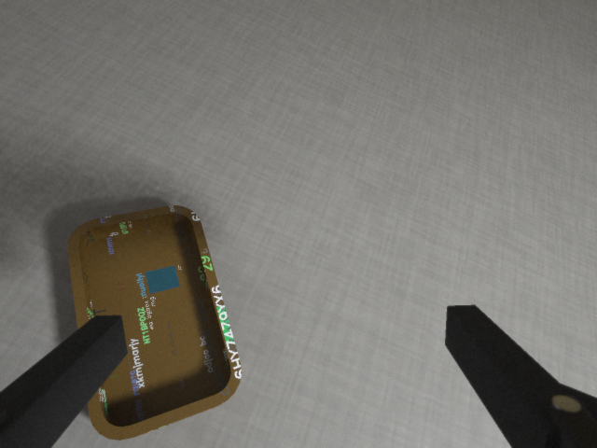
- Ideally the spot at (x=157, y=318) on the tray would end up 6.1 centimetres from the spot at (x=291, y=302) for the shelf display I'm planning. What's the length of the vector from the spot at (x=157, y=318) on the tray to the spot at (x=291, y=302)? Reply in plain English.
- It comes to 7.1 centimetres.
